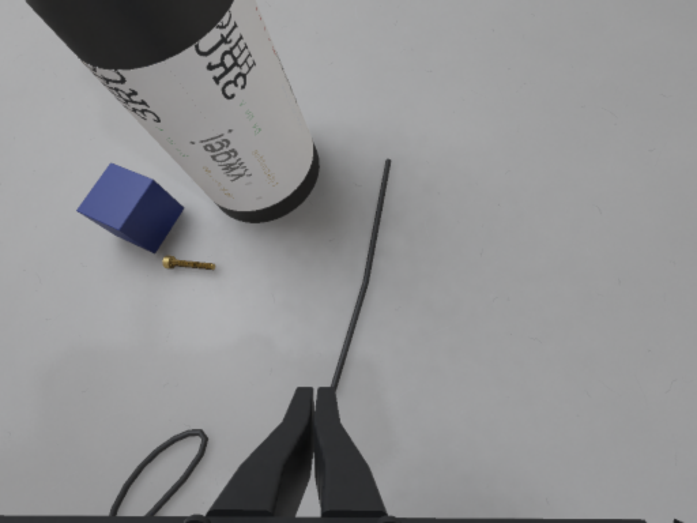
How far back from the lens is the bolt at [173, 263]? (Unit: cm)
About 24.8 cm
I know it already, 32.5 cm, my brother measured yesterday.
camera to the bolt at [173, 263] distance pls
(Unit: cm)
32.5 cm
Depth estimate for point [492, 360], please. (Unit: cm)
About 26.6 cm
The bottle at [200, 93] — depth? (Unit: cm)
About 21.2 cm
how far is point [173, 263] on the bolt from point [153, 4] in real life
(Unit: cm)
About 19.2 cm
